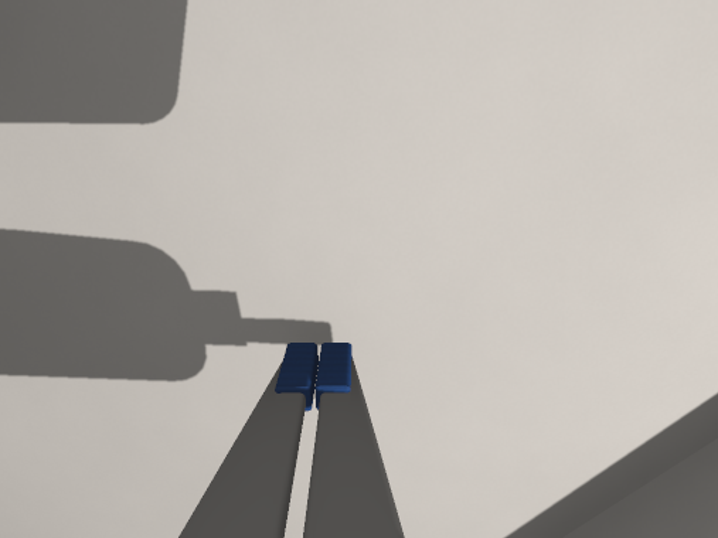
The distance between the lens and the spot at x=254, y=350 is 10.4 cm.
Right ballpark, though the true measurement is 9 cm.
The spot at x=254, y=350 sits 9 cm from the camera.
